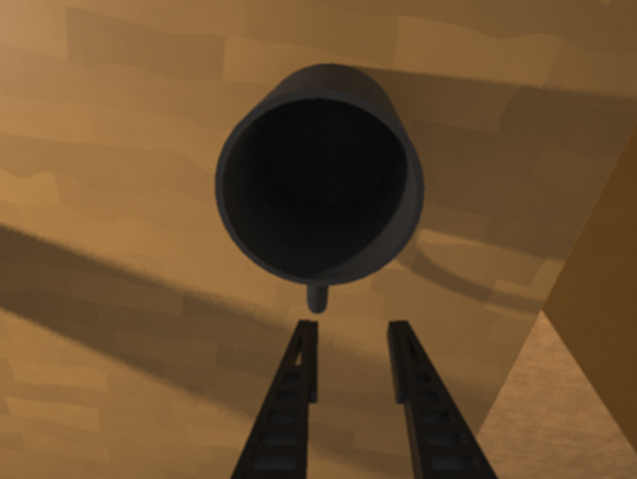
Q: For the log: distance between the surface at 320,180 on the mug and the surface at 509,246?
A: Somewhere around 5 inches.
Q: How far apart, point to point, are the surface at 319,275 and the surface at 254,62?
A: ~4.8 inches
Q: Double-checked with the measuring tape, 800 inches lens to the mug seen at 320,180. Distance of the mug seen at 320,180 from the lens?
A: It looks closer to 9.7 inches, so I'd double-check that 800 inches.
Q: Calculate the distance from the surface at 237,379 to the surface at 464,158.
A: Just about 9.2 inches.
